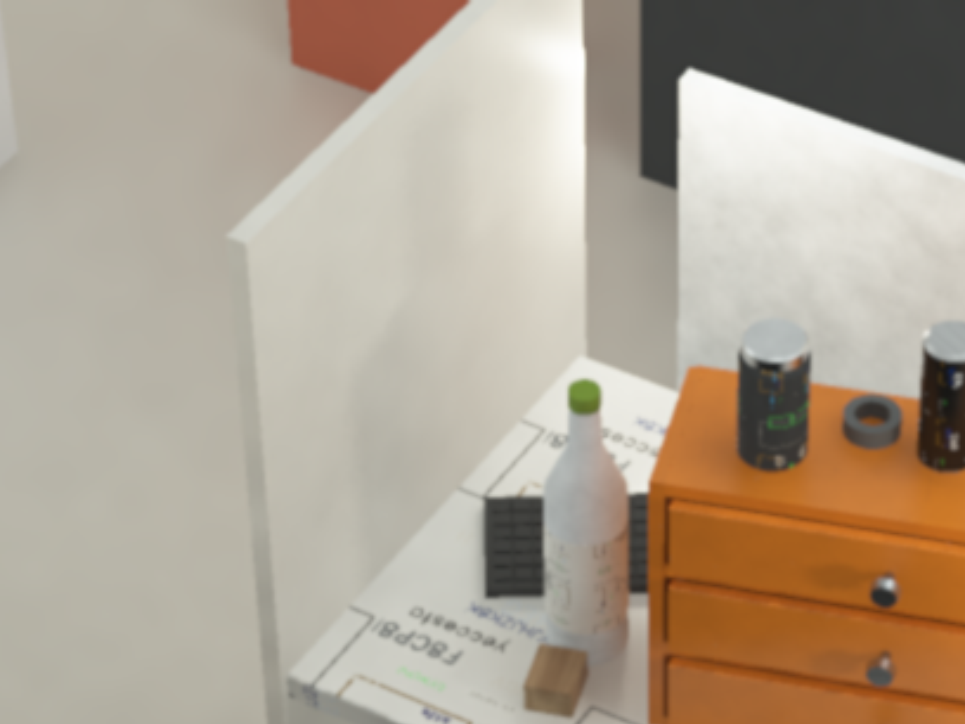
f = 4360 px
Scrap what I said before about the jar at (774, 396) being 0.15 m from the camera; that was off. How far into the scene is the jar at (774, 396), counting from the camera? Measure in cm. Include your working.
True span ~ 13.5 cm
Endpoints: (771, 471), (776, 320)
Span in pixels = sqrt((776 - 771)**2 + (471 - 320)**2) = 151 px
Depth = focal length * true span / span in pixels = 4360 * 13.5 / 151 = 389.8 cm
